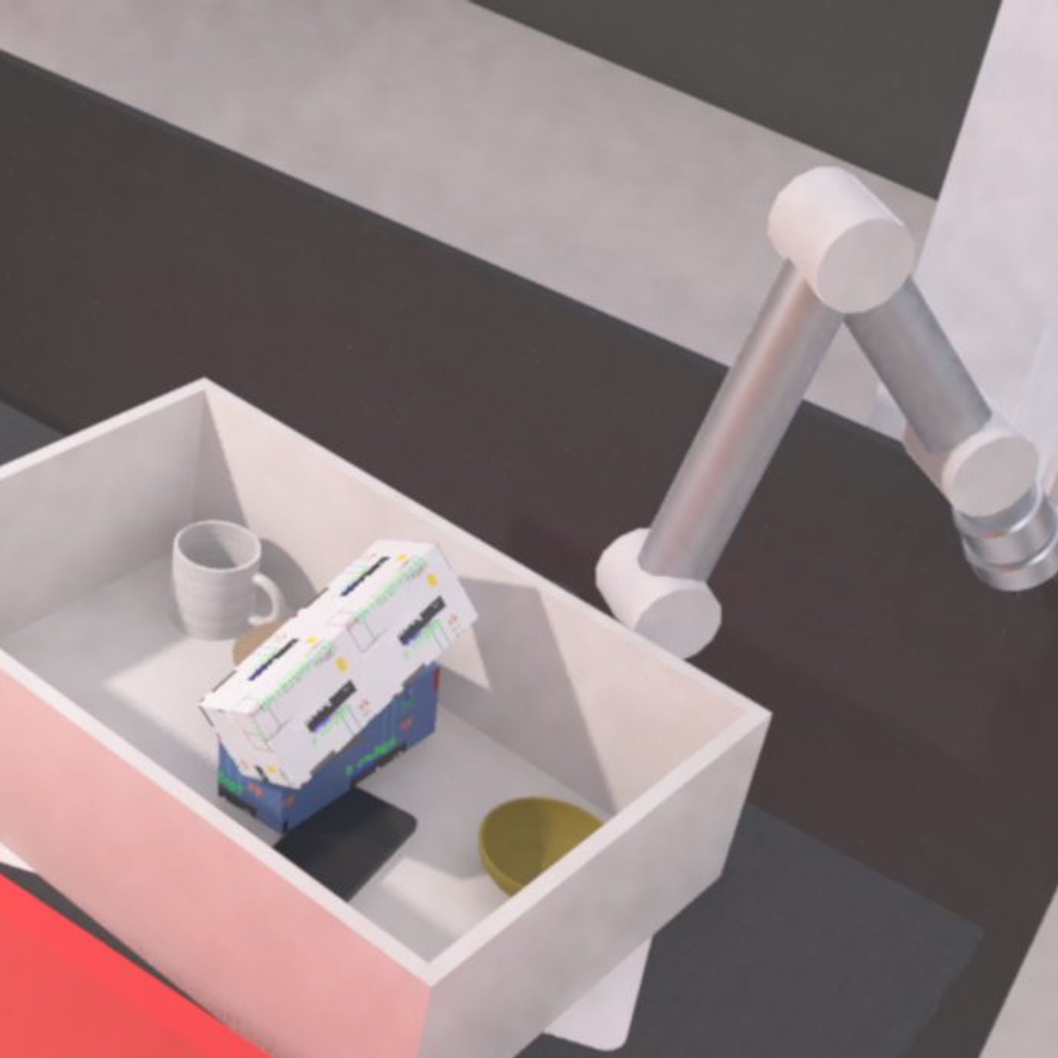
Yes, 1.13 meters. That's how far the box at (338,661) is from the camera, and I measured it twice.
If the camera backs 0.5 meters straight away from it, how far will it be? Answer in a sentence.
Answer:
That would be 1.63 meters.
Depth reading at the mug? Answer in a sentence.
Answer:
The mug sits 1.31 meters from the camera.
